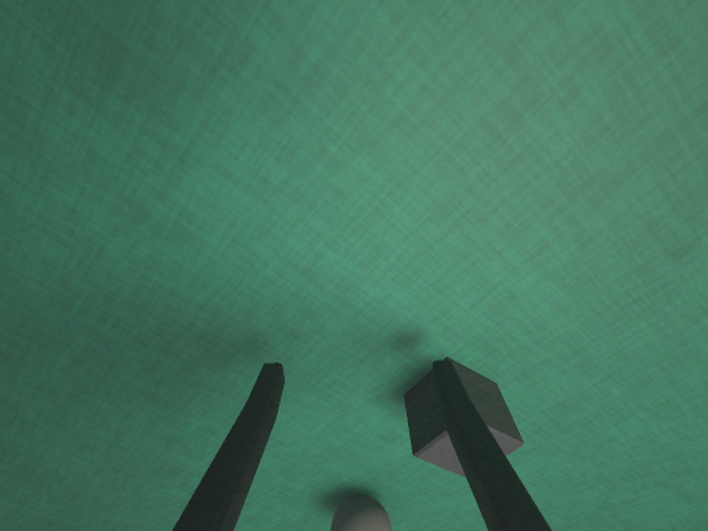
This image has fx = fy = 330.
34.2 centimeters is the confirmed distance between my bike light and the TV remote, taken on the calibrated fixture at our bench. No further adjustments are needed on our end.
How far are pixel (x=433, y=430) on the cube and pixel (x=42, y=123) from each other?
18.5 centimeters

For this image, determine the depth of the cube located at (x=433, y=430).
14.3 centimeters

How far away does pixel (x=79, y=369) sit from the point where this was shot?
16.7 centimeters

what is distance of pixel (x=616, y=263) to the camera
13.5 centimeters

